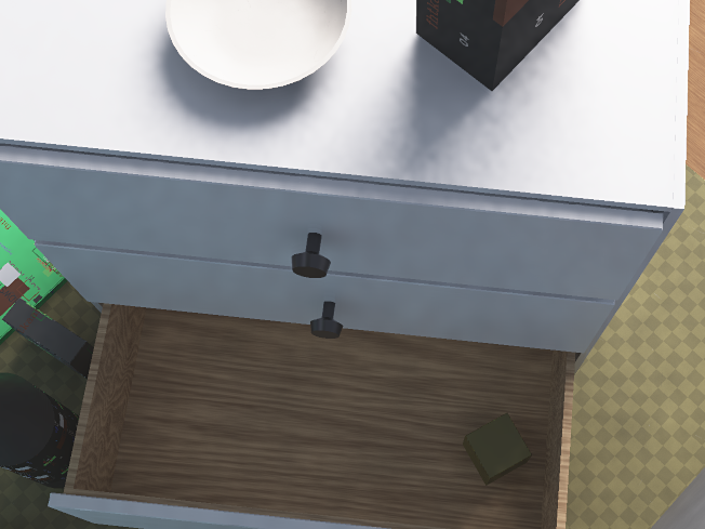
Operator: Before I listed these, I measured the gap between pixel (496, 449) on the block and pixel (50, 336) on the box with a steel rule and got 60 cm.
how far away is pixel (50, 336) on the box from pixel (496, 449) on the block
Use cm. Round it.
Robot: I get 60 cm.
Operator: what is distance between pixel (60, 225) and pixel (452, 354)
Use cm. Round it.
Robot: Straight line: 61 cm.
